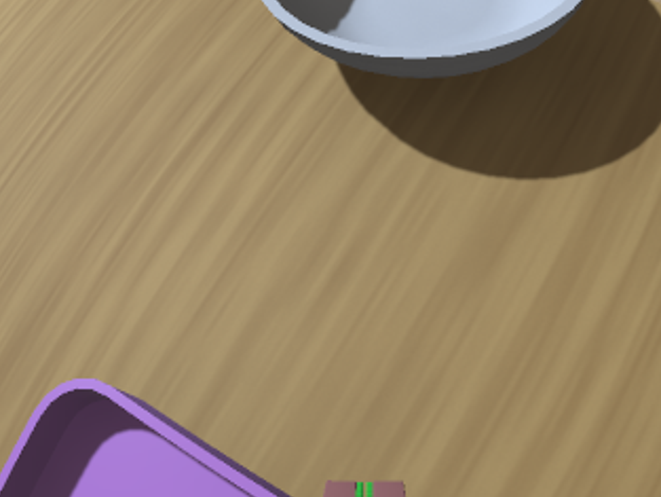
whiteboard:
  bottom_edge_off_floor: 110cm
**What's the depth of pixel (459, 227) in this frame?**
It's 14.7cm away.

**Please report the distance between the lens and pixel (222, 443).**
I'd say 13.7cm.

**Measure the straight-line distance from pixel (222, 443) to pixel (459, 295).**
It comes to 6.3cm.

